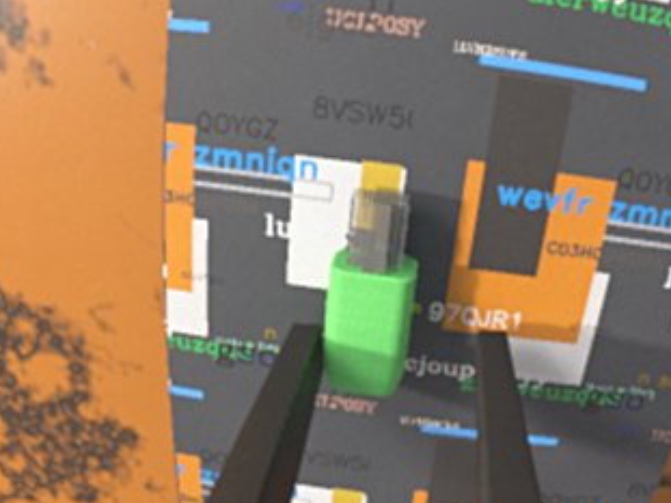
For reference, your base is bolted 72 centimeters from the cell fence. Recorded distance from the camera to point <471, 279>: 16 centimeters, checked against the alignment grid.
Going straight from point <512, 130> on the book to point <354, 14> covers 4.1 centimeters.
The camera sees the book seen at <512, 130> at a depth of 14.5 centimeters.
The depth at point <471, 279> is 16 centimeters.
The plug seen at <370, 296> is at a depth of 15 centimeters.
